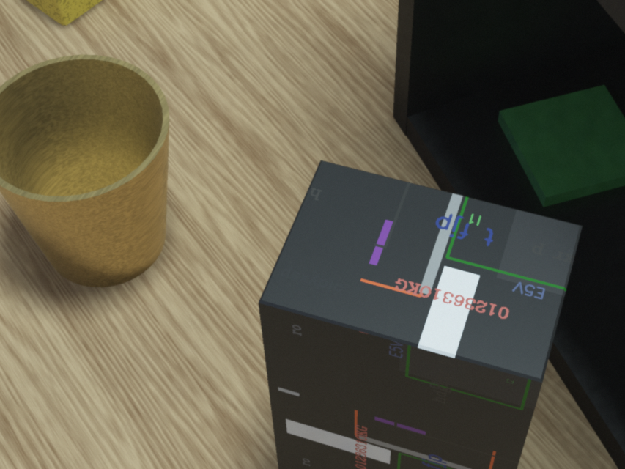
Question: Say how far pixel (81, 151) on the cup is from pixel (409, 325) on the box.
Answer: Looks like 0.285 m.

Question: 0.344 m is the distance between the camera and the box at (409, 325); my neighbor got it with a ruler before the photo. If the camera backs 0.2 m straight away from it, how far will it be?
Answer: It works out to 0.544 m.

